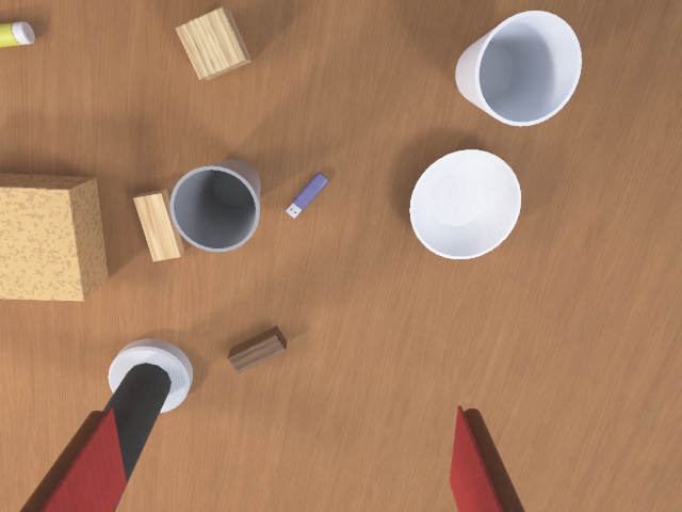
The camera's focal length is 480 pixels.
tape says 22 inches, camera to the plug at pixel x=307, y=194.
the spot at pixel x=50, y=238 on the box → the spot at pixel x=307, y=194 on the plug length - 11 inches
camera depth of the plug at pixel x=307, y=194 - 22 inches
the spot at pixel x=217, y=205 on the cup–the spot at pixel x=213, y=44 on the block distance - 7 inches
